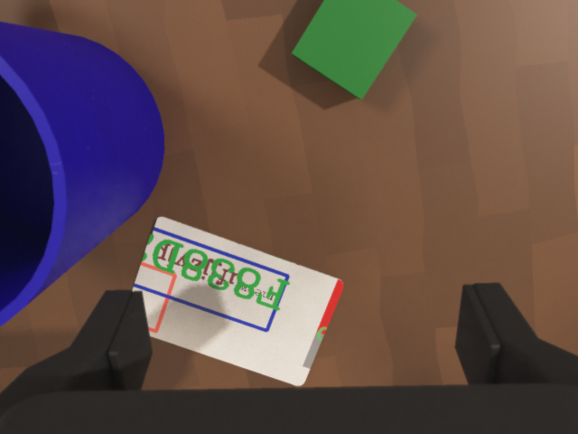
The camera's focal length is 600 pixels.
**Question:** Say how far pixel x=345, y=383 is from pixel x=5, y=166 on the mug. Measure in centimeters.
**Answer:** 17.4

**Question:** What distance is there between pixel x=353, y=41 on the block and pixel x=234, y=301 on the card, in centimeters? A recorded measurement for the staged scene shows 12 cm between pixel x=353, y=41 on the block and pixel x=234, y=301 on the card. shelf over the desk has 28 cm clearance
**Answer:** 12

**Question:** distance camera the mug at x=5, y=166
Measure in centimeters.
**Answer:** 24.6

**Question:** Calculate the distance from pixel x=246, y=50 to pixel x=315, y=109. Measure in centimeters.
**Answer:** 3.6

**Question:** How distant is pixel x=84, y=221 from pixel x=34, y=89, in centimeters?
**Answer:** 3.7

